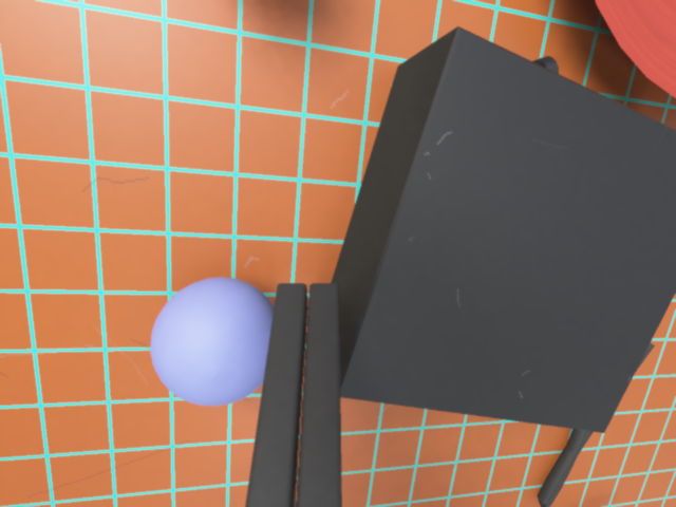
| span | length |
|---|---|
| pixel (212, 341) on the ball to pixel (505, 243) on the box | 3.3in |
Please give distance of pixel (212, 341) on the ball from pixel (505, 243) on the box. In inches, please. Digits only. 3.3
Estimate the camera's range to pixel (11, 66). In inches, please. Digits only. 3.9
